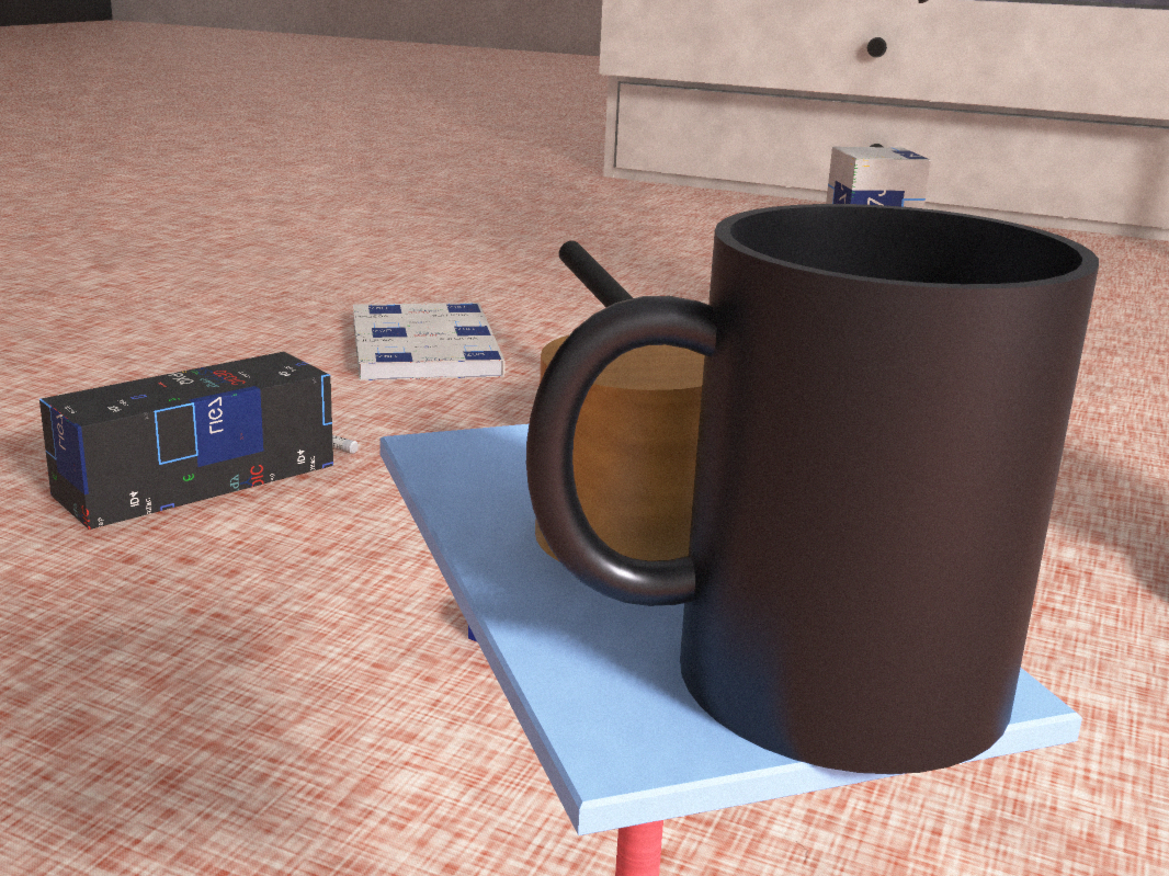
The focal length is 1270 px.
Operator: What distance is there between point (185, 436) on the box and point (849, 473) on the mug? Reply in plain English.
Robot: Taking depth into account, point (185, 436) on the box and point (849, 473) on the mug are 71 cm apart.
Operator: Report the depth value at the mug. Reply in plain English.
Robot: The range from the camera to the mug is 23.5 cm.
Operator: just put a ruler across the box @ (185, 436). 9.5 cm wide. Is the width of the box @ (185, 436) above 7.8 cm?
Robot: yes
